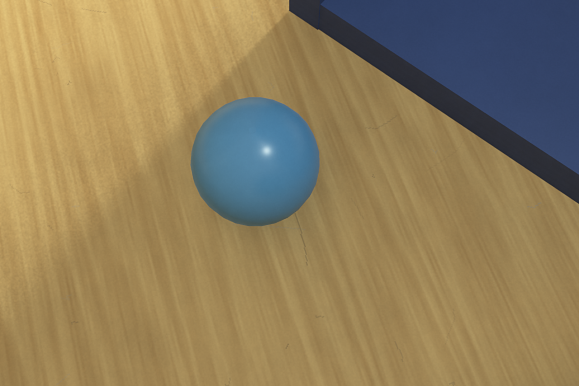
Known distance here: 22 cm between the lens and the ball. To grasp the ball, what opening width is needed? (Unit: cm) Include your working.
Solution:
Depth = 22.0 cm, as given
Edges: (191, 161), (319, 161)
Size in pixels = 319 − 191 = 128 px
Focal length ≈ 670 px
Real size = depth × size in pixels ÷ focal length = 22.0 × 128 ÷ 670 = 4.2 cm
